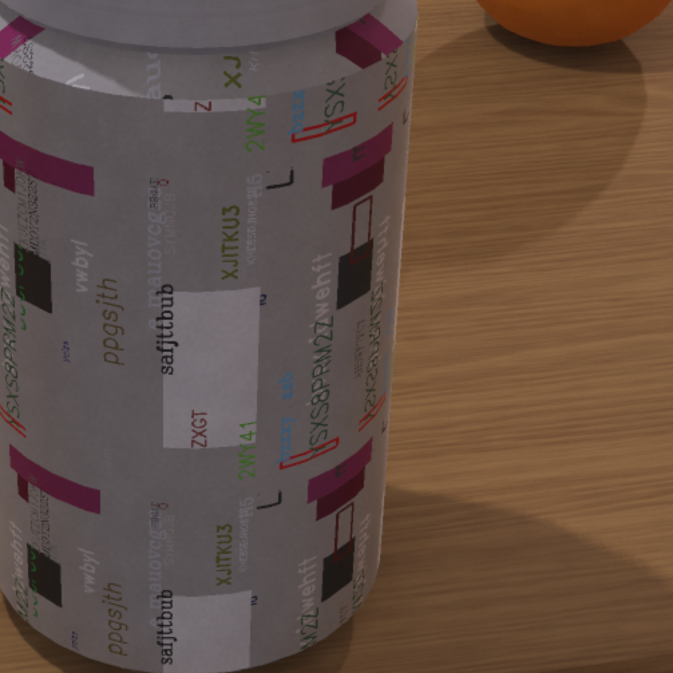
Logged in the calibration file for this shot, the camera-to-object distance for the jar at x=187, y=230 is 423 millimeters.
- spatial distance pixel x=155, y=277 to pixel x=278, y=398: 43 millimeters.
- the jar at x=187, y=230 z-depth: 423 millimeters.
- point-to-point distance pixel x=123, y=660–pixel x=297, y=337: 97 millimeters.
